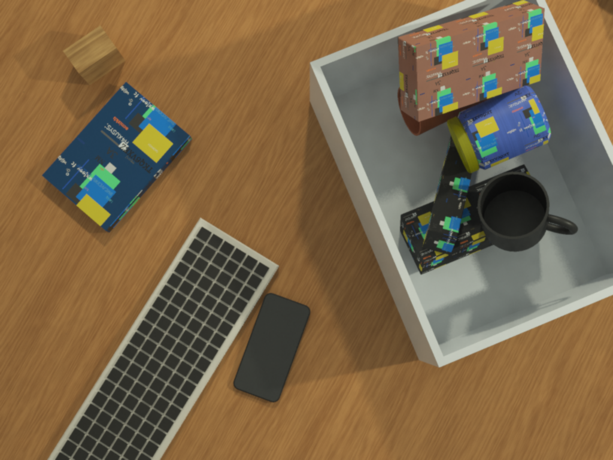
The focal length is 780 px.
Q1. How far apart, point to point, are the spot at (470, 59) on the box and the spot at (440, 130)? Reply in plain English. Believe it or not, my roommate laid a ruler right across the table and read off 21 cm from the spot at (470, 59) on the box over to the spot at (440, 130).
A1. The segment joining the spot at (470, 59) on the box and the spot at (440, 130) has a length of 21 cm.

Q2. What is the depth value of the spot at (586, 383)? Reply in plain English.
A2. The distance from the camera to the spot at (586, 383) is 107.6 cm.

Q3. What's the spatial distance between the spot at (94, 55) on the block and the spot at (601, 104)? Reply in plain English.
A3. The direct distance between the spot at (94, 55) on the block and the spot at (601, 104) works out to 71.8 cm.

